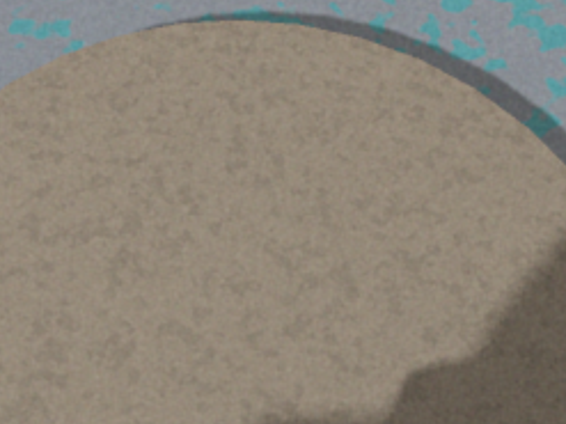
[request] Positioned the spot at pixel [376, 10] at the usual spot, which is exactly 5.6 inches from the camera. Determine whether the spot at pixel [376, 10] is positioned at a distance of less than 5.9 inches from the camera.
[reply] Yes
